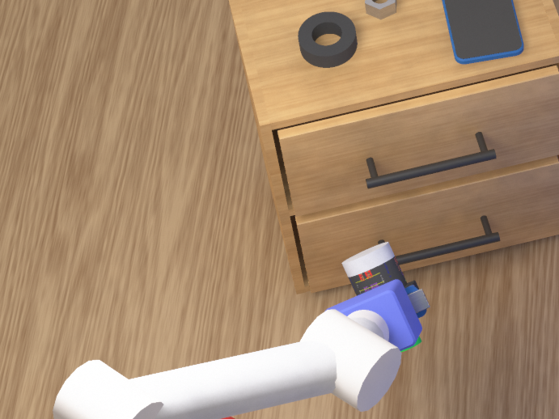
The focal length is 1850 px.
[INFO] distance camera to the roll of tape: 6 feet
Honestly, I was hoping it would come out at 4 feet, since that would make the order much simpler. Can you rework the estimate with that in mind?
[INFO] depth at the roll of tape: 6 feet
